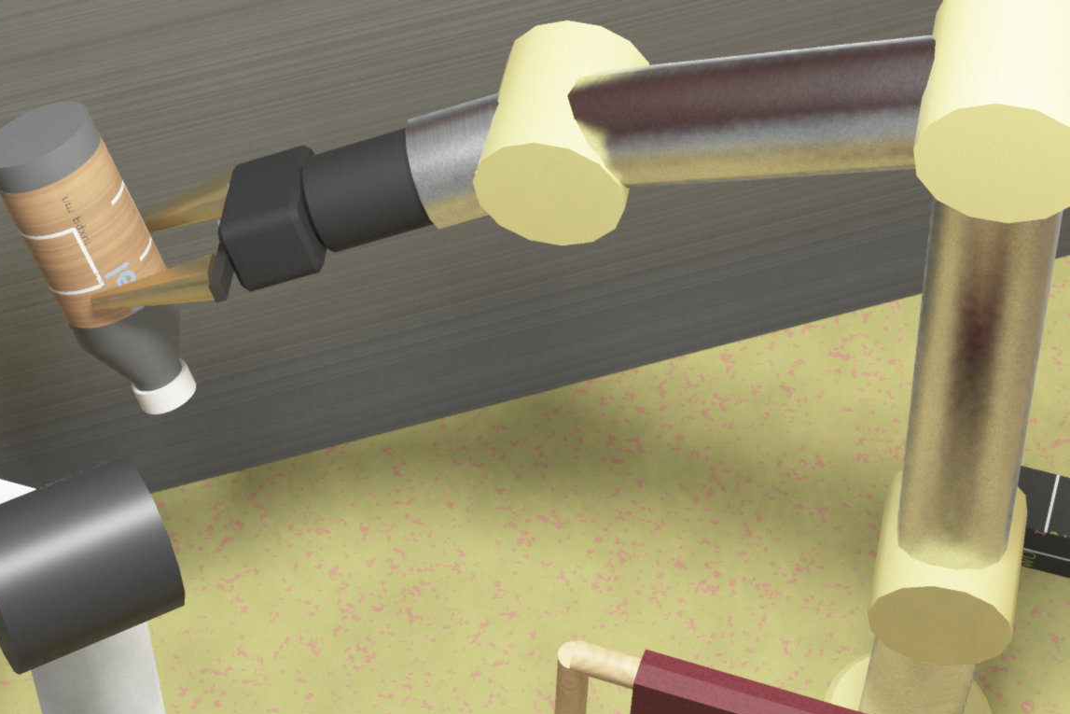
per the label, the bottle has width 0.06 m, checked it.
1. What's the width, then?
0.06 m
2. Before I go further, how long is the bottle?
0.18 m
